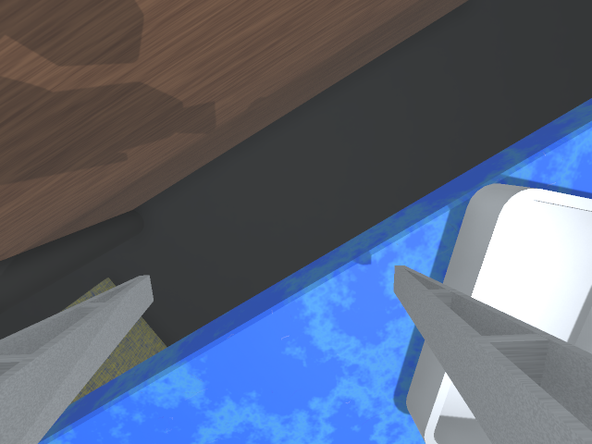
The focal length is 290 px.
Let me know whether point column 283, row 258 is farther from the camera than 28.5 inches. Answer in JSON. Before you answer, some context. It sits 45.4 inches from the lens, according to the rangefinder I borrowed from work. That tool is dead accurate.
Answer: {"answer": true}
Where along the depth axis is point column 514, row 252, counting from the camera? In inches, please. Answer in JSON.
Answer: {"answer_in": 6.7}
